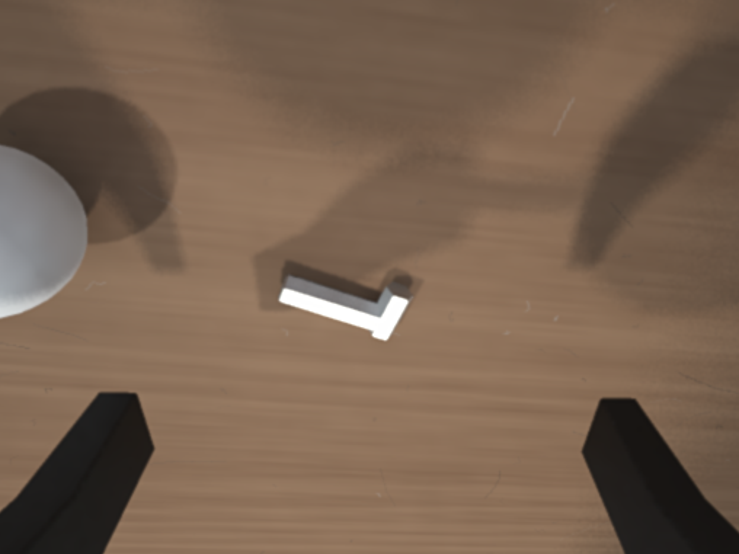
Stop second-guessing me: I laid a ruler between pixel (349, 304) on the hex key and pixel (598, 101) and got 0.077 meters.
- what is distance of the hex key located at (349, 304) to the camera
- 0.126 meters
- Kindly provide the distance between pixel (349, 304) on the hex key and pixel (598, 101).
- 0.077 meters
